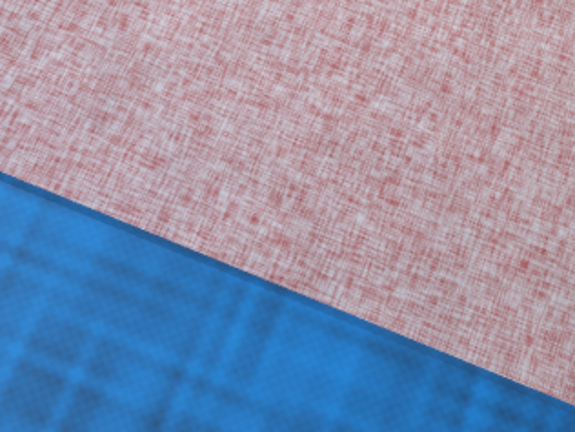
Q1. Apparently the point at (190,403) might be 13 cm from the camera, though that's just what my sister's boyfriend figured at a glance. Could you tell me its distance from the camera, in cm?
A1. Maybe 11 cm.

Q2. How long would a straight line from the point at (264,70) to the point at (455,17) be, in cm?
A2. About 21 cm.

